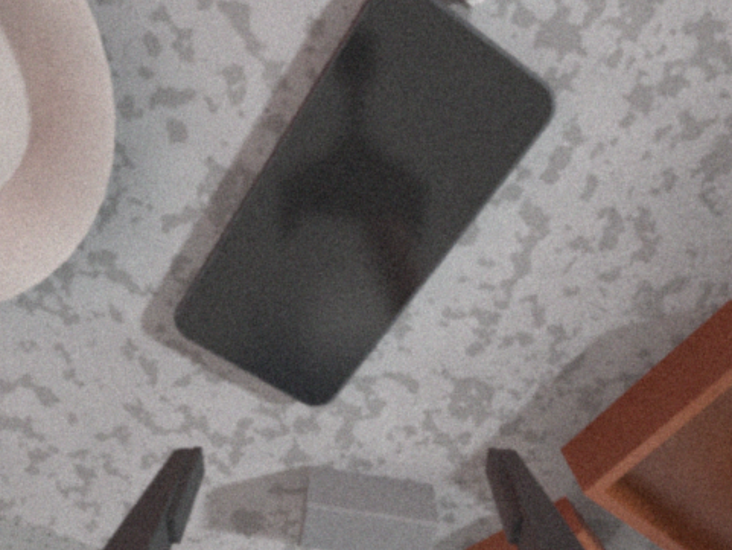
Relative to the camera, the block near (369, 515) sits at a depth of 21.1 cm.
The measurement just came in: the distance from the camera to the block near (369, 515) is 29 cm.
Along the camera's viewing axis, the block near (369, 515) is 29 cm out.
